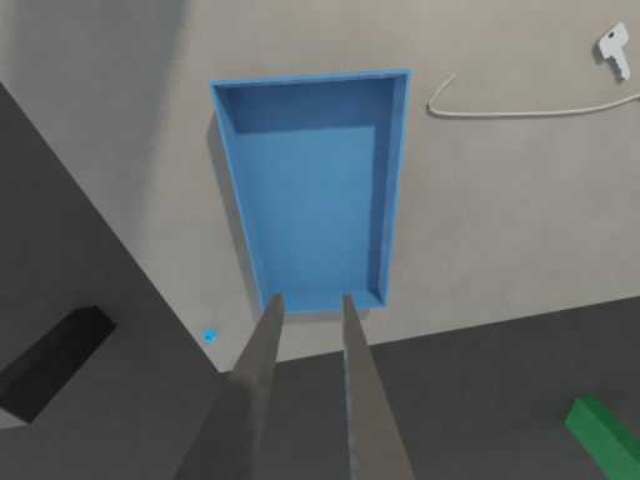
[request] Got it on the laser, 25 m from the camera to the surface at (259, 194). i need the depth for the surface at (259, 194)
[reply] 25 m can't be right. It looks like about 25.2 cm.
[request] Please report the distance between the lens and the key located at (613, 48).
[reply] It's 19.9 cm away.
